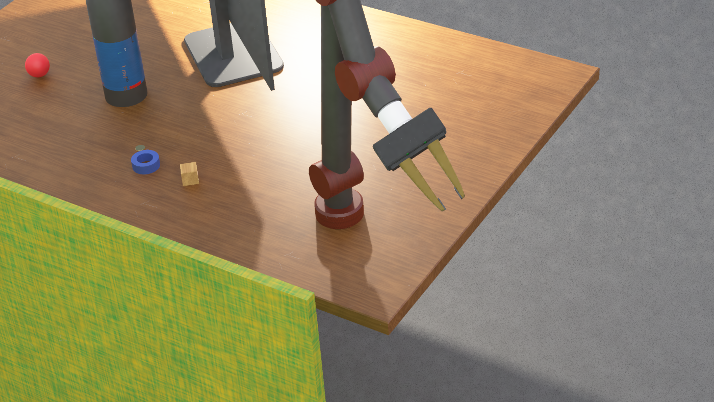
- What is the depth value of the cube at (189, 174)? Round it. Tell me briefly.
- The depth is 283 centimeters.
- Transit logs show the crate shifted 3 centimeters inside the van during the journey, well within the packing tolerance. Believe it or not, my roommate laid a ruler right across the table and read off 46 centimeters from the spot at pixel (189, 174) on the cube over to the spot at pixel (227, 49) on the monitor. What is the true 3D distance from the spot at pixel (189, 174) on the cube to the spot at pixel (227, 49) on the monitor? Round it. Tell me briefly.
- 46 centimeters
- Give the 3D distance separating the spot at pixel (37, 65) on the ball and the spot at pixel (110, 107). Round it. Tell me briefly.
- I get 22 centimeters.
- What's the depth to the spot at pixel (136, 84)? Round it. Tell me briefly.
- 332 centimeters.
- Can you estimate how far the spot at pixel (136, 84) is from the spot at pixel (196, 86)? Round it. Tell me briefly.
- It comes to 14 centimeters.
